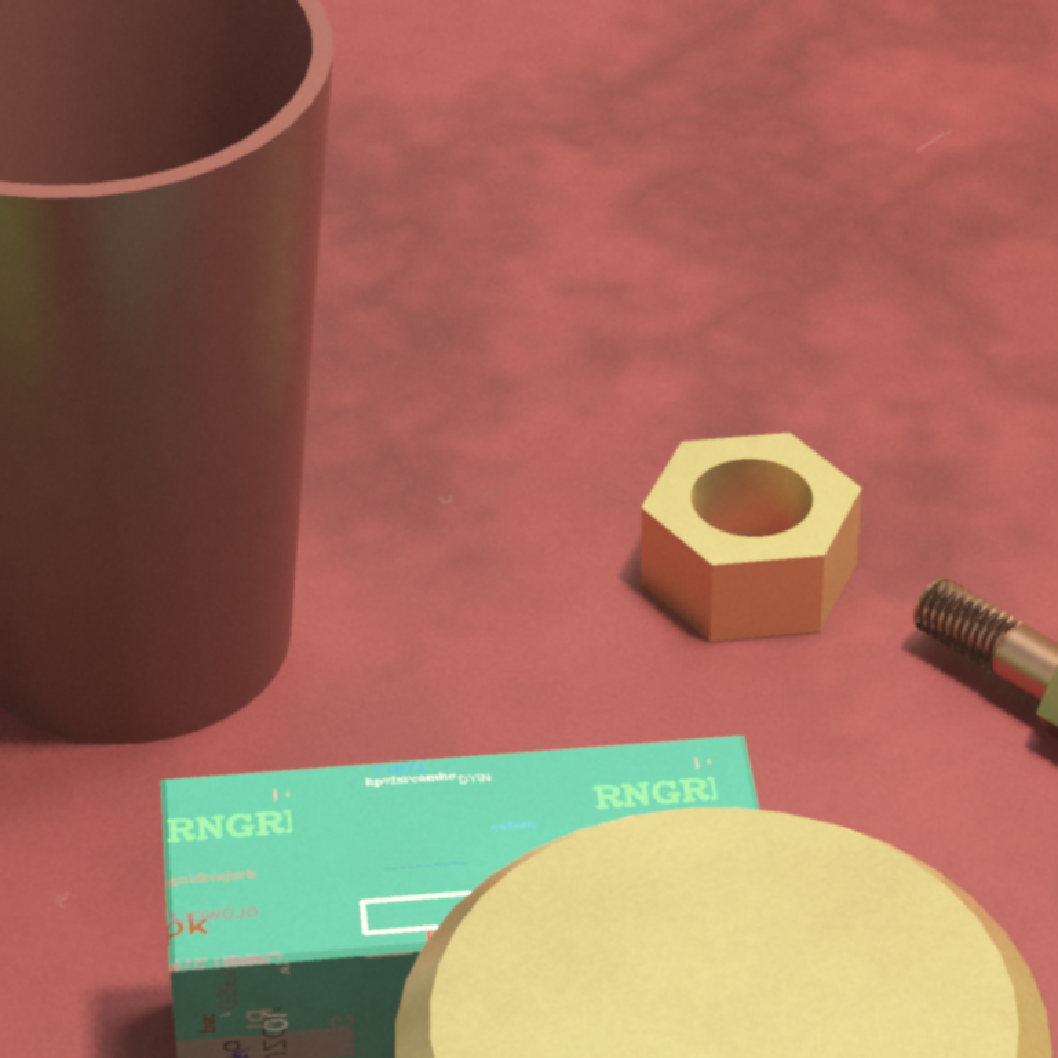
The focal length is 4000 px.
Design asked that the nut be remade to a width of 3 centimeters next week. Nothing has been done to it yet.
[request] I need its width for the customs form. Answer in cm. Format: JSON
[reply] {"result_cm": 3.6}
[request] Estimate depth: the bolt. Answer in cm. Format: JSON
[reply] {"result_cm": 64.1}
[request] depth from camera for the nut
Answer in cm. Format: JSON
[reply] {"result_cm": 65.1}
